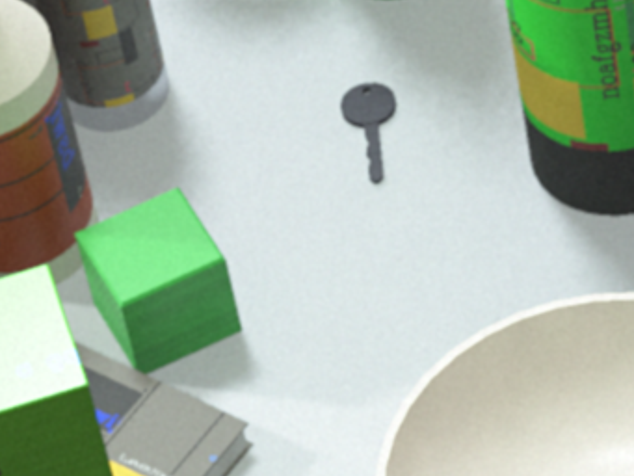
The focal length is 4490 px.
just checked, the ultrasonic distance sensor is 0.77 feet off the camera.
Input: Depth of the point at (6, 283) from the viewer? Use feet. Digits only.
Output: 4.7
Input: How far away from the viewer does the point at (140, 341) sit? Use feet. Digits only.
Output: 5.9
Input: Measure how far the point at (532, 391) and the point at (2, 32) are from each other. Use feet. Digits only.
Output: 0.8
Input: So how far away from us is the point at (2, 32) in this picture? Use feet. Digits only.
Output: 5.8
